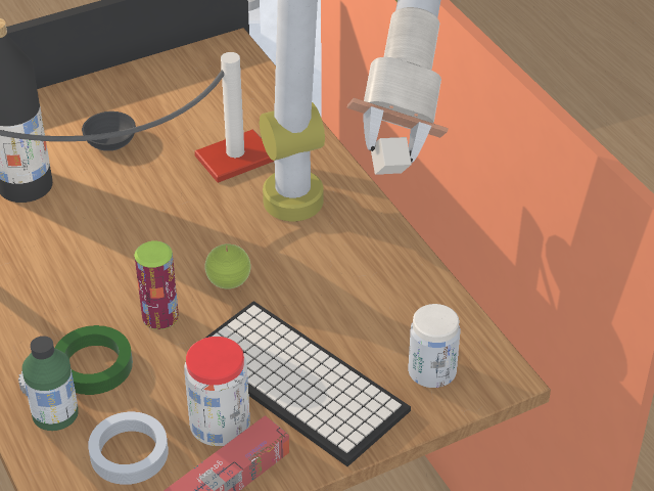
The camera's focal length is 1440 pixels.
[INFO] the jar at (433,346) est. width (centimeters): 7
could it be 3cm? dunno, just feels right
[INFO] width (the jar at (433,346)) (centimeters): 7
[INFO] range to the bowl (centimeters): 242
